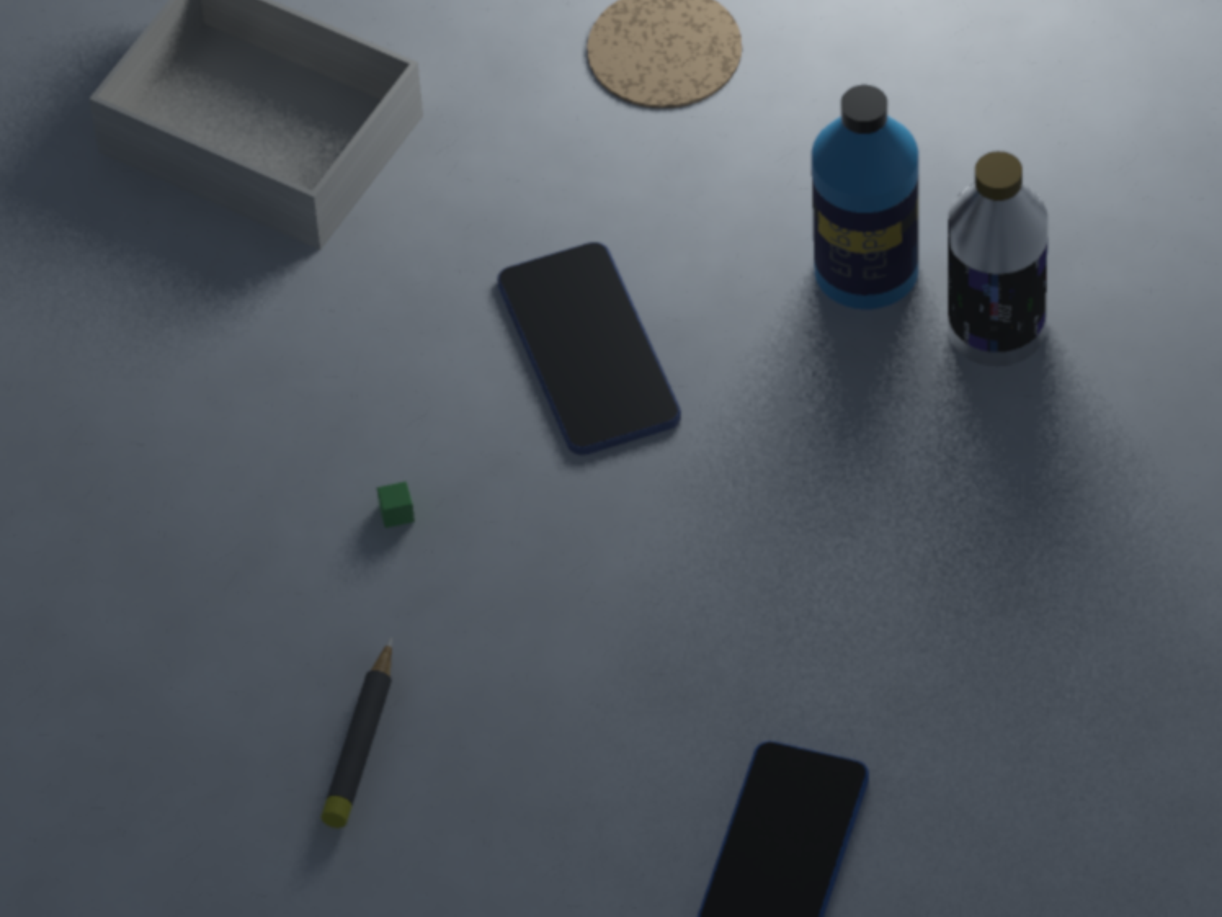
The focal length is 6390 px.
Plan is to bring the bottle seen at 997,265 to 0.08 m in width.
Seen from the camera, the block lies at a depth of 4.02 m.
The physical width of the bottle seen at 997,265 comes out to 0.06 m.
